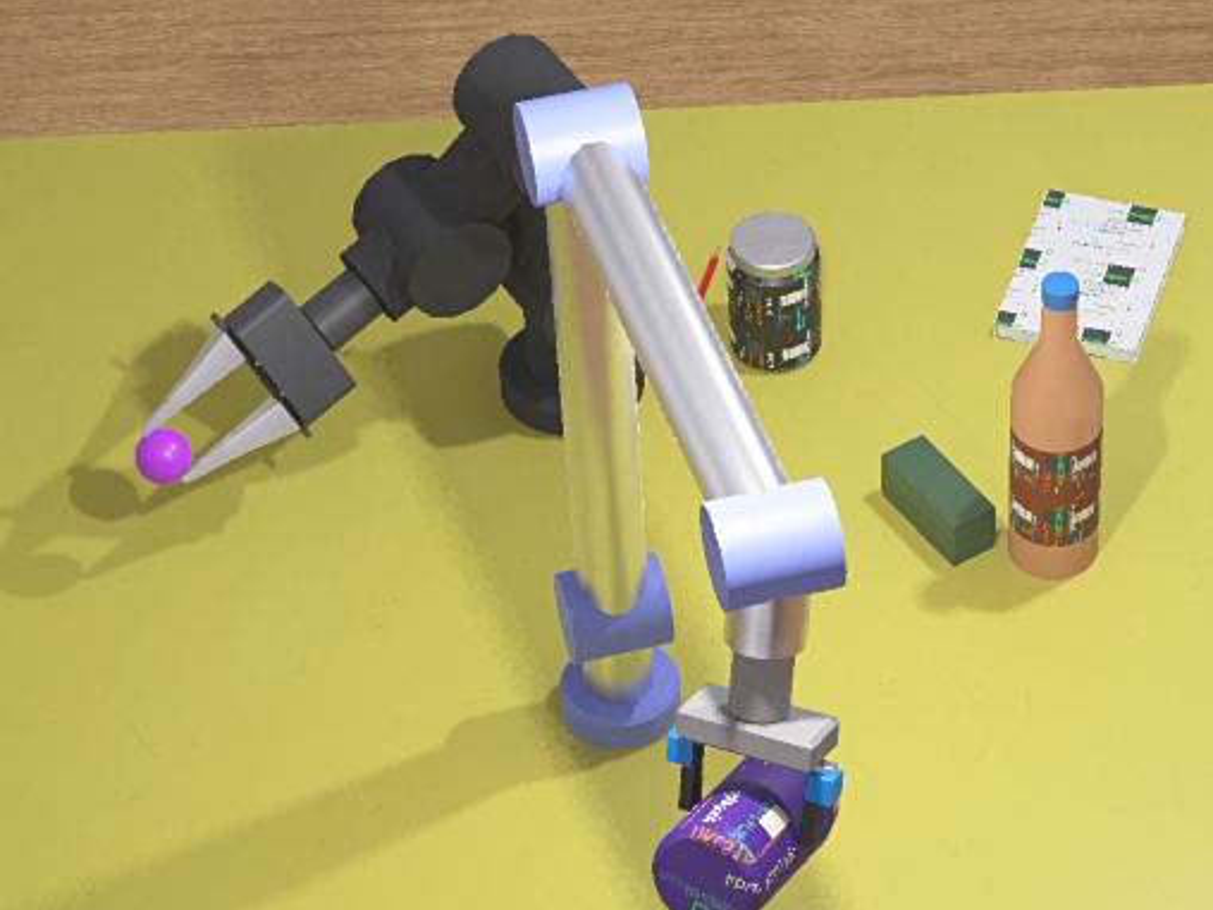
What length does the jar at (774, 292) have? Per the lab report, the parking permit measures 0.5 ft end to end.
0.5 ft

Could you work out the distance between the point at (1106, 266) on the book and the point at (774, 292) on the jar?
1.1 ft

